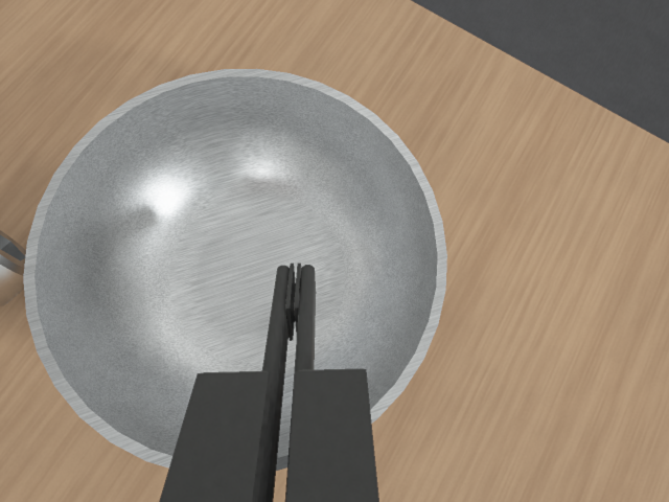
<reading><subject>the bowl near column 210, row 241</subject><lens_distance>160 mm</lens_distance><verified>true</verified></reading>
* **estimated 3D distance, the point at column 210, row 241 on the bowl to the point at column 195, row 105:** 50 mm
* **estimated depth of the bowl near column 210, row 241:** 160 mm
